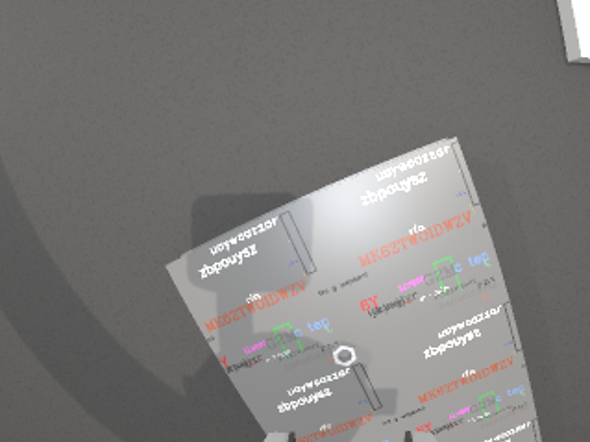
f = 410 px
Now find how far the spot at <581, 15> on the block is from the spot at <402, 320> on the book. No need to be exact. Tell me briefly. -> Approximately 17 cm.
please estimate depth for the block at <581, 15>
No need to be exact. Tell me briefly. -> Around 14 cm.
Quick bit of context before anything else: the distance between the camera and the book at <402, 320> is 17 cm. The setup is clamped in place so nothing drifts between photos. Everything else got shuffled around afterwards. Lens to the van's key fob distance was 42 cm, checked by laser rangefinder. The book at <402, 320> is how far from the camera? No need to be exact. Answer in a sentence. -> The answer is 17 cm.
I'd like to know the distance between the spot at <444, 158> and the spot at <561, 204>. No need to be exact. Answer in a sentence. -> I get 7 cm.
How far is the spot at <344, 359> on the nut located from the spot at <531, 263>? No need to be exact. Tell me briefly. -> Straight line: 10 cm.
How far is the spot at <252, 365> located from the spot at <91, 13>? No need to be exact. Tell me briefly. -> 20 cm
